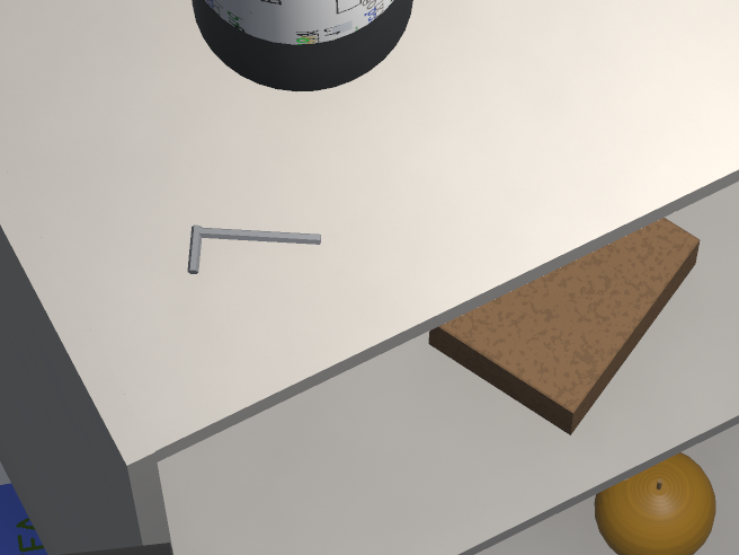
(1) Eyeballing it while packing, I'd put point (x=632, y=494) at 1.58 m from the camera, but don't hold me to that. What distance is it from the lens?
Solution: about 1.89 m
